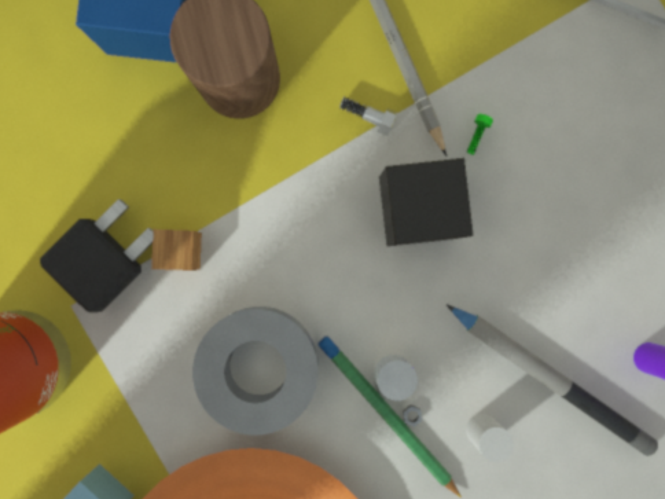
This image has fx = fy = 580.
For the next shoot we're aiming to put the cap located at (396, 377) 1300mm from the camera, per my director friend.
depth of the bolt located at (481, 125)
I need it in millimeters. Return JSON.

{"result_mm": 317}

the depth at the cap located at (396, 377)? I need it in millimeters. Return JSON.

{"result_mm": 302}

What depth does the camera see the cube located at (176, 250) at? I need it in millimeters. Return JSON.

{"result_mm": 299}

